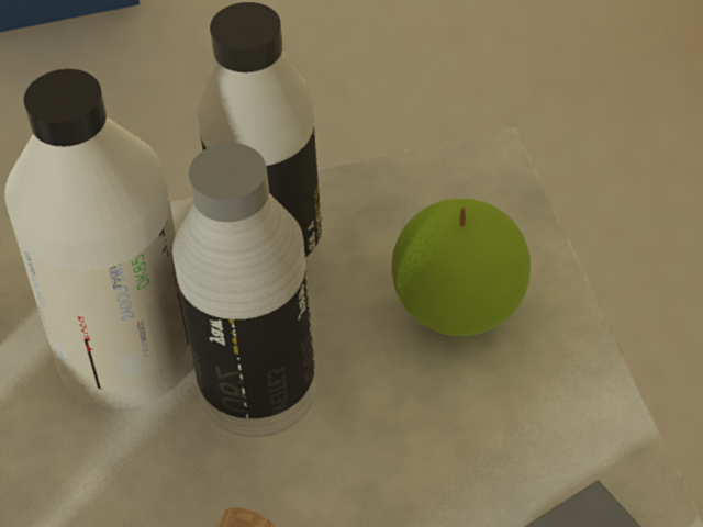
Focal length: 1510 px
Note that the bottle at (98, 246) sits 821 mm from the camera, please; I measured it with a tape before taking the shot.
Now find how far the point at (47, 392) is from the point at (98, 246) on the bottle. 165 mm
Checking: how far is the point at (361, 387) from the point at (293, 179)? 137 mm
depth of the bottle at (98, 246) 821 mm
